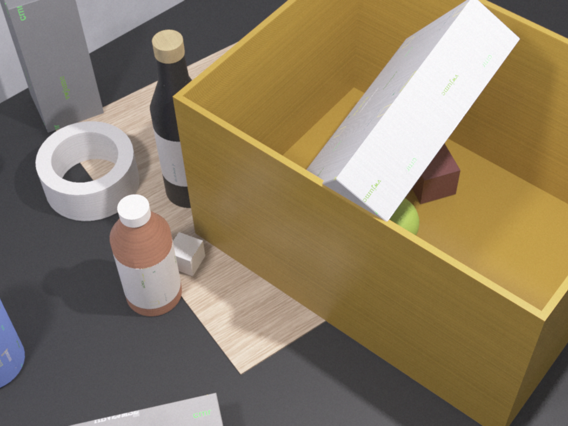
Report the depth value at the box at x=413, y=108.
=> 82.5 cm.
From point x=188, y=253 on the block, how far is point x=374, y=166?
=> 29.4 cm.
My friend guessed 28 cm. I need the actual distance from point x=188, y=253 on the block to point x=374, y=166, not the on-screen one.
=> 29.4 cm.
